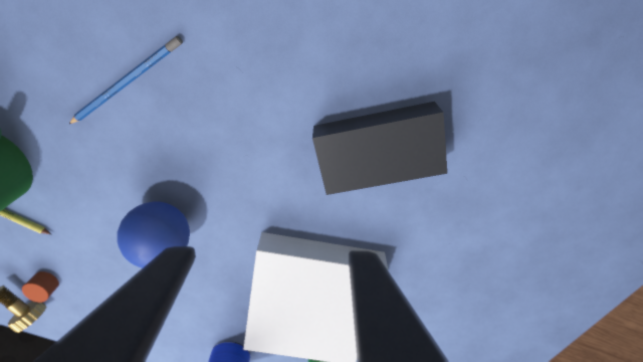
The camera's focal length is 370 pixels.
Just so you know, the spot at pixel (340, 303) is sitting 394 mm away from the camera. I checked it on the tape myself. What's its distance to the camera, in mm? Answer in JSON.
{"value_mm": 394}
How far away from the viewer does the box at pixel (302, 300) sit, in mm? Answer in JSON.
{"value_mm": 393}
